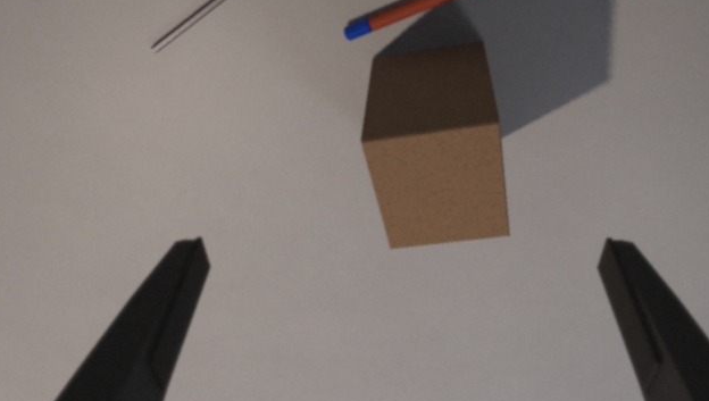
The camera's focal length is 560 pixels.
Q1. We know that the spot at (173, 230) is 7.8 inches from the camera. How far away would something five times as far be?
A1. 39 inches.

